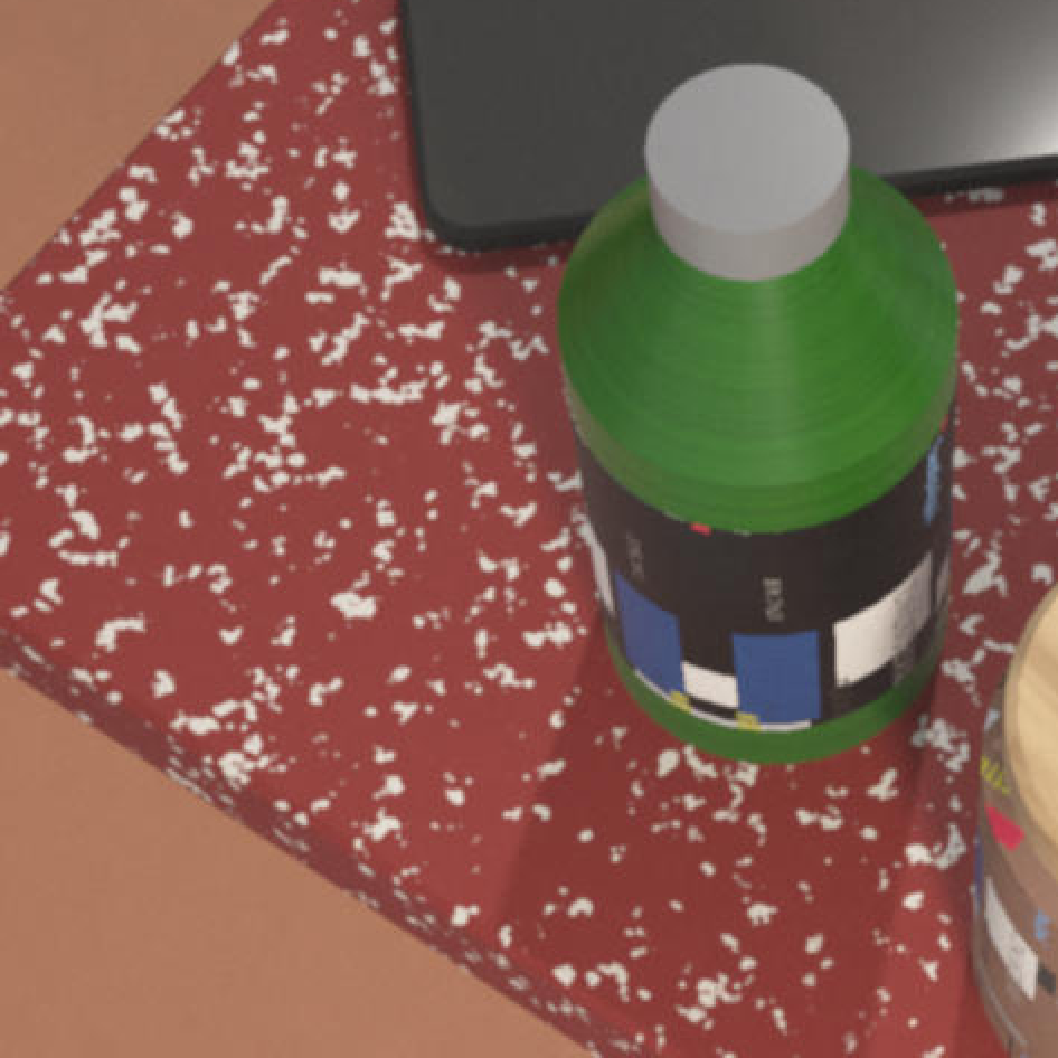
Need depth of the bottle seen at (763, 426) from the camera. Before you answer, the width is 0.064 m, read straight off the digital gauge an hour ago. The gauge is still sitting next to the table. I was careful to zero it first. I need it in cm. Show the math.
Real span = 6.4 cm, as given
Opposite edges: (571, 414), (953, 414)
Apparent span = 953 - 571 = 382 px
Focal length ~ 3430 px
Distance = focal length * real span / apparent span = 3430 * 6.4 / 382 = 57.5 cm
